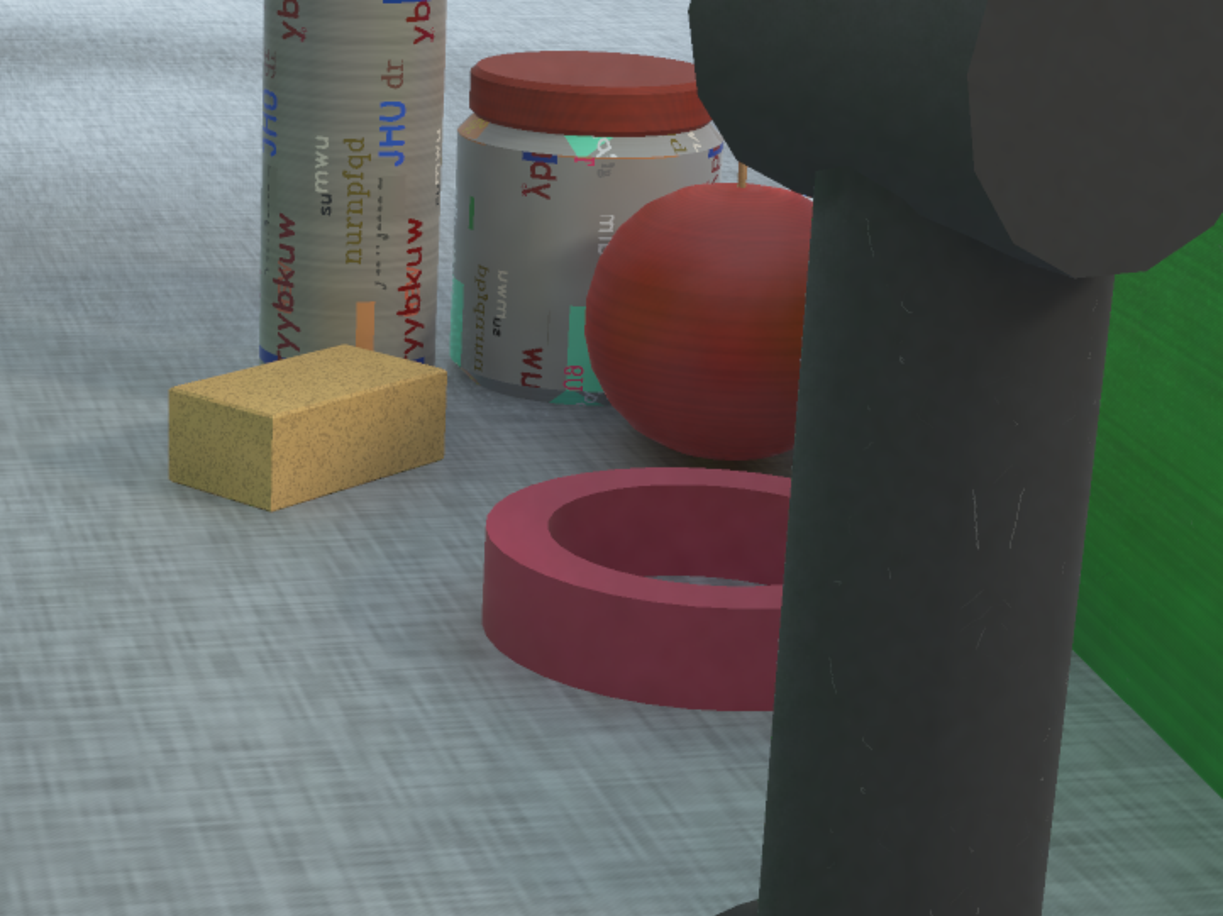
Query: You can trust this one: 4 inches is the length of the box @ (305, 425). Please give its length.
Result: 4 inches
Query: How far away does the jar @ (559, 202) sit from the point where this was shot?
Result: 40 inches
